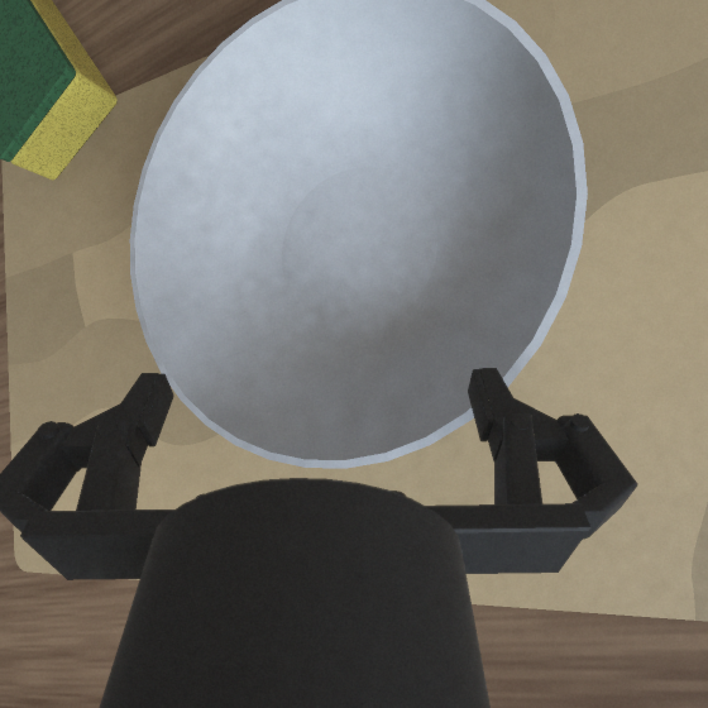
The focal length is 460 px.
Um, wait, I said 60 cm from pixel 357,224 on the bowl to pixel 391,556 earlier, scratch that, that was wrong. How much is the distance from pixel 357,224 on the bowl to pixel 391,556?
17.2 cm
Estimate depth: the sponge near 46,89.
25.5 cm
